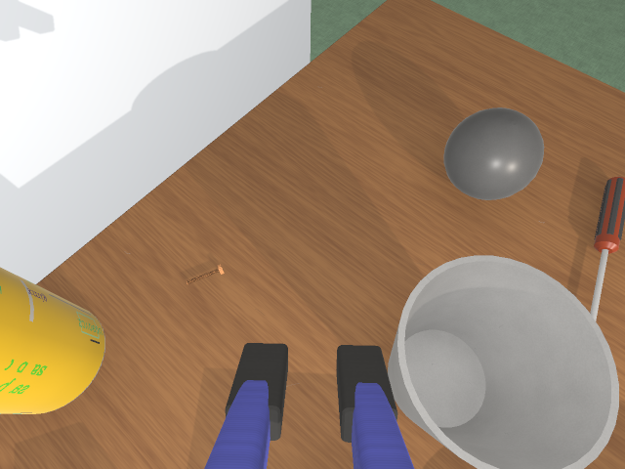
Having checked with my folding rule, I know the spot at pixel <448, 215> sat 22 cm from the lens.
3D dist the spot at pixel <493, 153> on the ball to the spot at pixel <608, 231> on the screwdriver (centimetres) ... 8.4
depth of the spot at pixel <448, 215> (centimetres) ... 22
